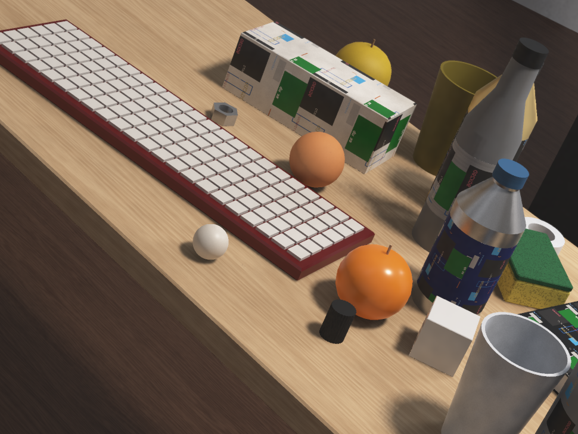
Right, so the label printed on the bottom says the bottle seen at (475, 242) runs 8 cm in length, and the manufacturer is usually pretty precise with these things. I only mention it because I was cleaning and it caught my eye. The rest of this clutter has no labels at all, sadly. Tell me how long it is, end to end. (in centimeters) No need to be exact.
8

